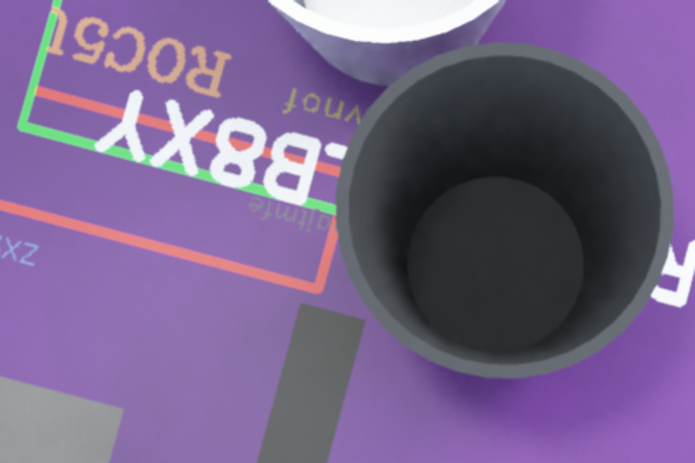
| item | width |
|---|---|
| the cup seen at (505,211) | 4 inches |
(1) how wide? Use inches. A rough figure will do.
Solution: 4 inches
